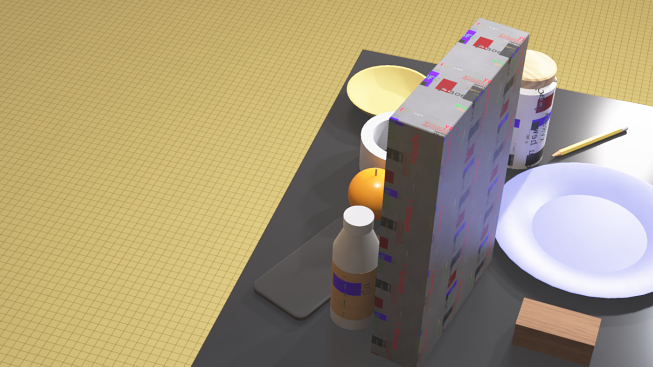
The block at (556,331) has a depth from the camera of 45.2 in.
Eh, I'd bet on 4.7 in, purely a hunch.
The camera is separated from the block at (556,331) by 45.2 in.
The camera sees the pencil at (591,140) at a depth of 56.4 in.
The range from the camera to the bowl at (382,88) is 59.5 in.
